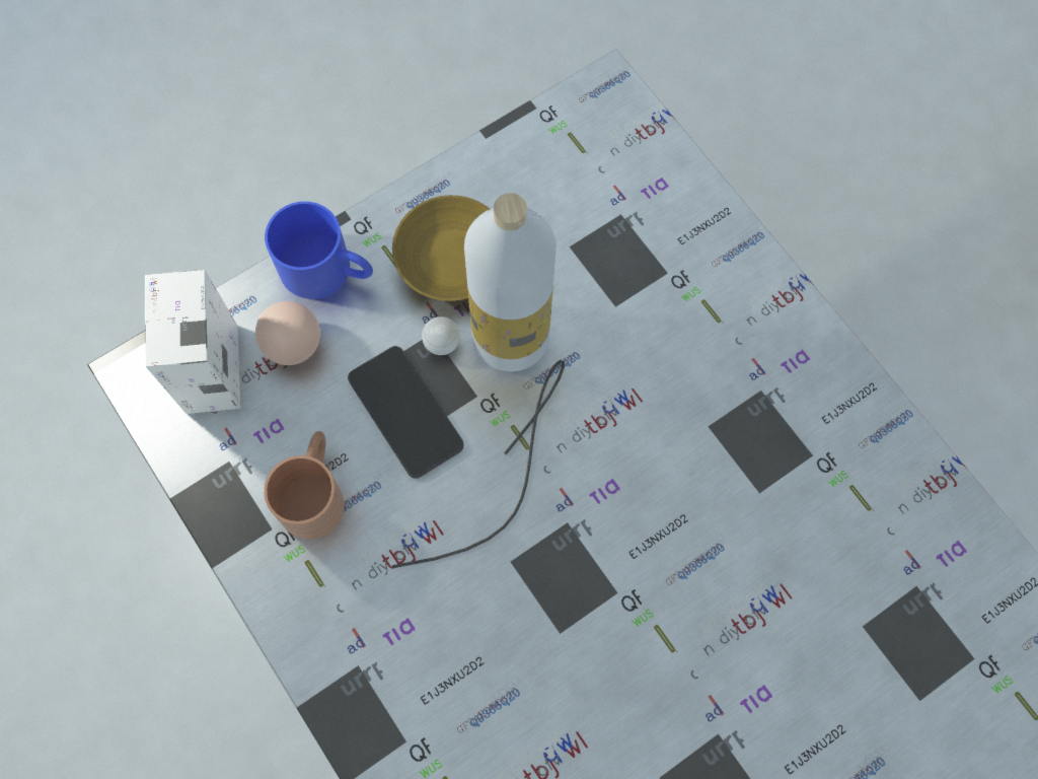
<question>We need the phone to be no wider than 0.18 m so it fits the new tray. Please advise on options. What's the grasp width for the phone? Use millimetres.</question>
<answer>69 mm</answer>
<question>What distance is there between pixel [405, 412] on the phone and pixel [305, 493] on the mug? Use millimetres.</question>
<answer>140 mm</answer>
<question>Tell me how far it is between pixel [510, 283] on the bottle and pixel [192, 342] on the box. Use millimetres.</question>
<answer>330 mm</answer>
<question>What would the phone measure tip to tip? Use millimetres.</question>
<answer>142 mm</answer>
